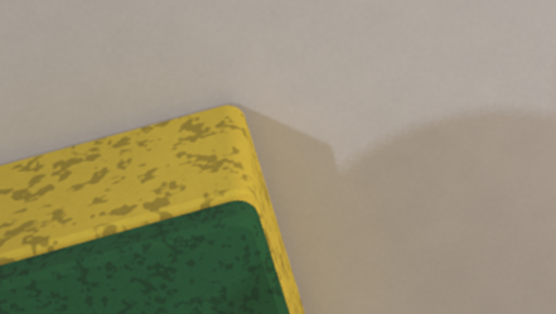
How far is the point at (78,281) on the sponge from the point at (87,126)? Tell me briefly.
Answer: Estimated: 3.9 centimeters.
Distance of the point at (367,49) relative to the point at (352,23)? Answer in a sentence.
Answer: They're about 0.6 centimeters apart.
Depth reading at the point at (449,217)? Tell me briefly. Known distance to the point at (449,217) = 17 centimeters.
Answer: Using the given value, 17 centimeters.
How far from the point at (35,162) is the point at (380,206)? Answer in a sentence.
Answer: I get 6.2 centimeters.
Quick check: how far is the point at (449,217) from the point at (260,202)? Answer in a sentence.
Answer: It comes to 5 centimeters.
